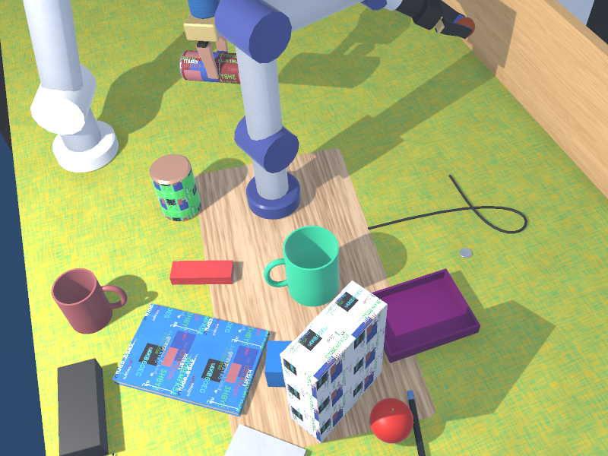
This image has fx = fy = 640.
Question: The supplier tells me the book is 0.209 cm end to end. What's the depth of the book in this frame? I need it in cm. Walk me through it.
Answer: 0.209 cm can't be right, so I'll go by the picture.
Actual span ≈ 20.9 cm
Edges: (132, 341), (254, 374)
Span in the image = sqrt((254 - 132)^2 + (374 - 341)^2) = 126 px
Depth = focal length * actual span / span in the image = 640 * 20.9 / 126 = 106.2 cm
